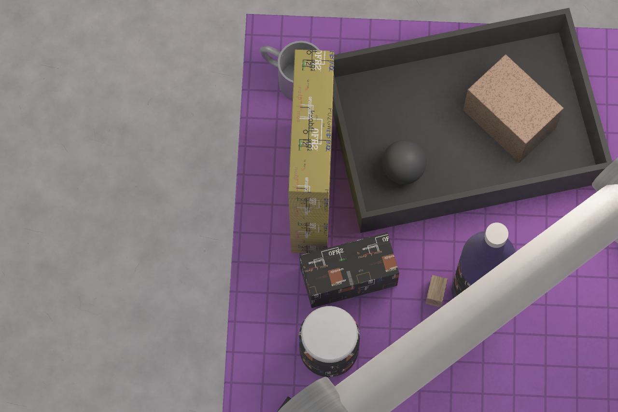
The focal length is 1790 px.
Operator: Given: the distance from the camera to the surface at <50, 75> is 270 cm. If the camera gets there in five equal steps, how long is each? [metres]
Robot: 0.54 m
